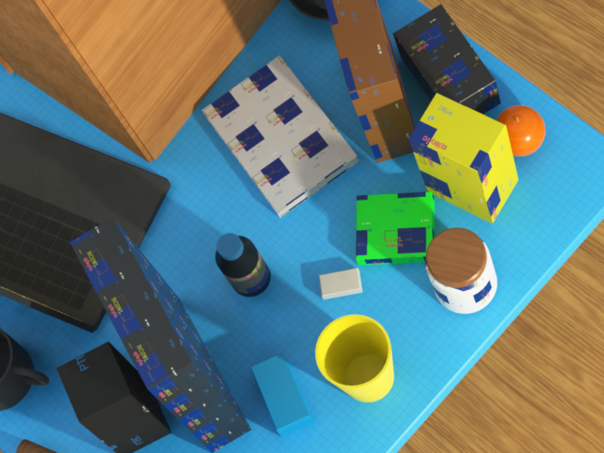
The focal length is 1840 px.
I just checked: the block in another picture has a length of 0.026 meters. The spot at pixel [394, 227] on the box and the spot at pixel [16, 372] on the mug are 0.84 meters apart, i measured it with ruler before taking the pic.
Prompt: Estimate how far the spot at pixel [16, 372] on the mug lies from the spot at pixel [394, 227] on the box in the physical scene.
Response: 0.84 meters

